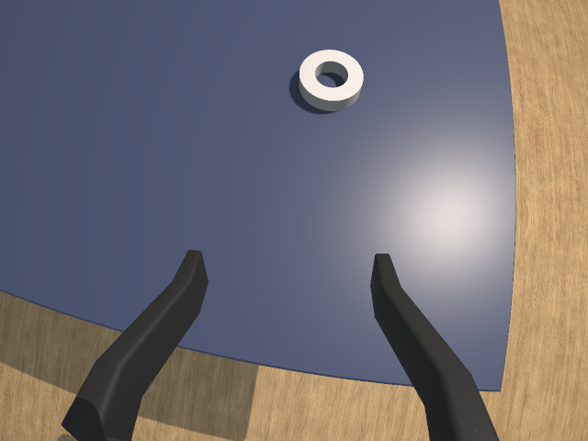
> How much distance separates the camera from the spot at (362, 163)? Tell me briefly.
35.4 centimeters.
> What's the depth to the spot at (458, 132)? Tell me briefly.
Estimated at 36.4 centimeters.
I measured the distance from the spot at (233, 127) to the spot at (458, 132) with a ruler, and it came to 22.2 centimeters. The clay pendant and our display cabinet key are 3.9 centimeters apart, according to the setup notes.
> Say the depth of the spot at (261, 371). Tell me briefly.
The camera is 108.3 centimeters from the spot at (261, 371).
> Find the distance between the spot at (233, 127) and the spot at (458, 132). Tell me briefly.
The answer is 22.2 centimeters.
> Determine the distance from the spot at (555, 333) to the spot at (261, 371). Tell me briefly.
It comes to 99 centimeters.
